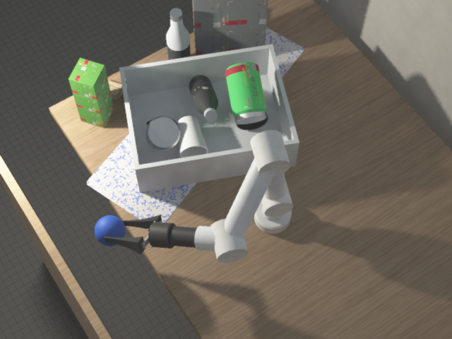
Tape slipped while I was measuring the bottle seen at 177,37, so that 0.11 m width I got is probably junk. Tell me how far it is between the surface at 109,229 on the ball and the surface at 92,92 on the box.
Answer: Around 0.36 m.
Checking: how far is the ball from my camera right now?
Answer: It's about 1.81 m away.
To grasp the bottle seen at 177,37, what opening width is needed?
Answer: That'd be about 0.06 m.
